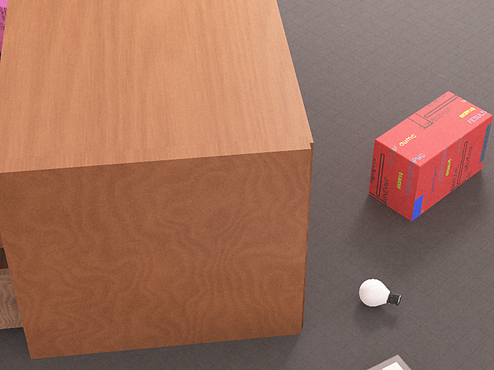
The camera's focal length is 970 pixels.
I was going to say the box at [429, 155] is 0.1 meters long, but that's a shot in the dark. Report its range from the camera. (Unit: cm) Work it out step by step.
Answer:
True size ≈ 15.6 cm
Opposite edges: (372, 195), (485, 111)
Apparent size = √((485 − 372)² + (195 − 111)²) = 141 px
Depth = focal length × true size / apparent size = 970 × 15.6 / 141 = 107.3 cm
